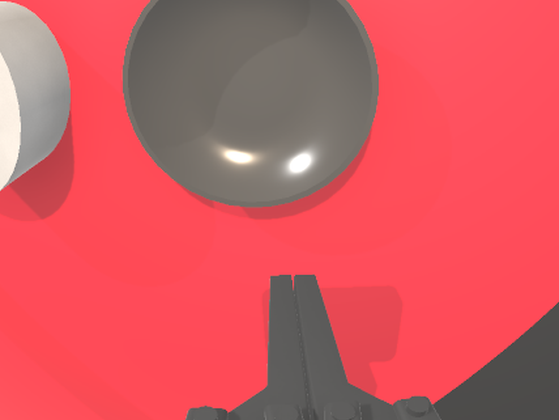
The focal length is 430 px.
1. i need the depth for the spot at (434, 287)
~25.4 cm
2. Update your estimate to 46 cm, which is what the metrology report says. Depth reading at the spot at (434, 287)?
46 cm
